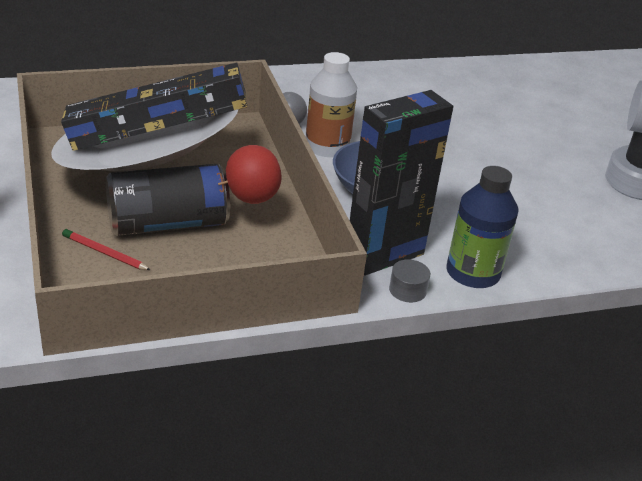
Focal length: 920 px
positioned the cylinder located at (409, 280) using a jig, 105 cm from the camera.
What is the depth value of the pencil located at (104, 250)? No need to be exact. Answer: 107 cm
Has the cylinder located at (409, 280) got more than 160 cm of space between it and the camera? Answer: No
